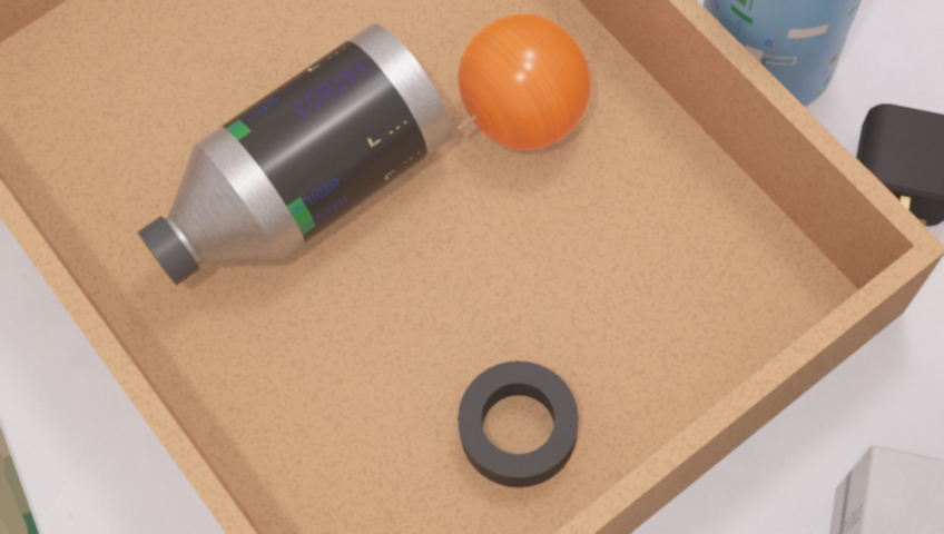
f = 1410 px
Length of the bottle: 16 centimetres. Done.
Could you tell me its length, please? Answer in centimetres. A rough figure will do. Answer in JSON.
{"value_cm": 16}
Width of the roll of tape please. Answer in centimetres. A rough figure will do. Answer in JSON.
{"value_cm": 6}
